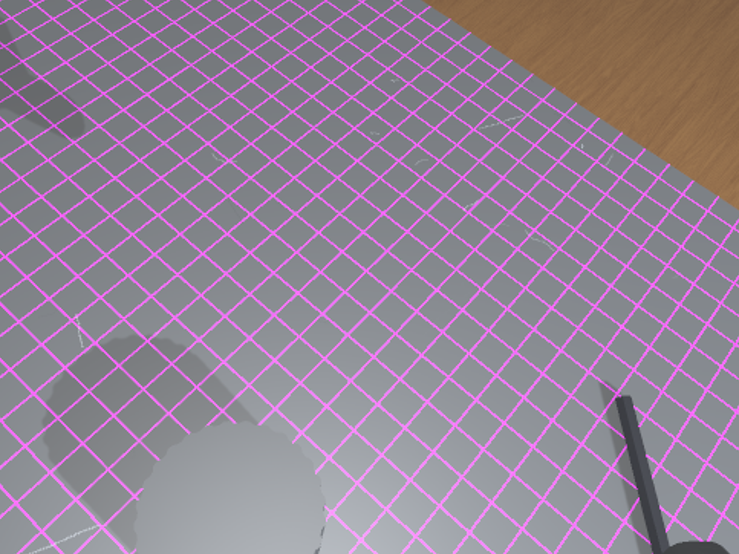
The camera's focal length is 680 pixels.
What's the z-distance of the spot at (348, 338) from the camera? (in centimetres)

26.7 cm

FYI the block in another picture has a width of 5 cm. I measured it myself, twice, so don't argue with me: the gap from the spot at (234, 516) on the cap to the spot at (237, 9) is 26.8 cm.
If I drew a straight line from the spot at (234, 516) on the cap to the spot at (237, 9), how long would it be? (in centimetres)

26.8 cm

